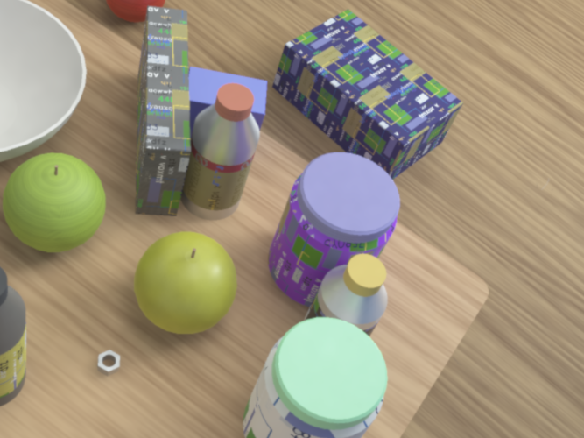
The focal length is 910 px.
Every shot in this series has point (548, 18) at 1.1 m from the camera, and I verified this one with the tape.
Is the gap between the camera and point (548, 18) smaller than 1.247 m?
Yes

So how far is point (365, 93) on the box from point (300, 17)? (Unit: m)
I get 0.181 m.

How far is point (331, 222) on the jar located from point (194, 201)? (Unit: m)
Straight line: 0.154 m.

